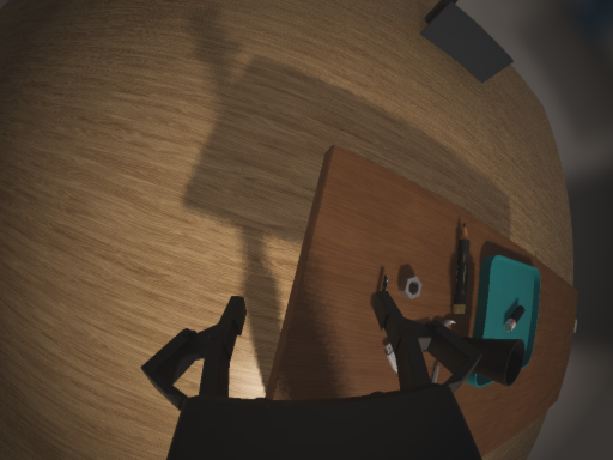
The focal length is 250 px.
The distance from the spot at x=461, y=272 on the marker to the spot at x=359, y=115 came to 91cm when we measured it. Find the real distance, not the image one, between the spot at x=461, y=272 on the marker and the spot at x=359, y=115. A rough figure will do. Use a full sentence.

Going straight from the spot at x=461, y=272 on the marker to the spot at x=359, y=115 covers 91cm.

